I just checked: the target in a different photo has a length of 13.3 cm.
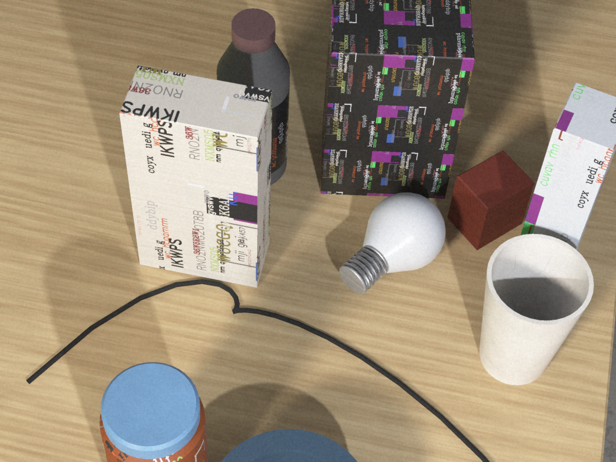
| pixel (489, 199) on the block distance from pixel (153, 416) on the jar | 31.5 cm |
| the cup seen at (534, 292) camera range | 87.8 cm |
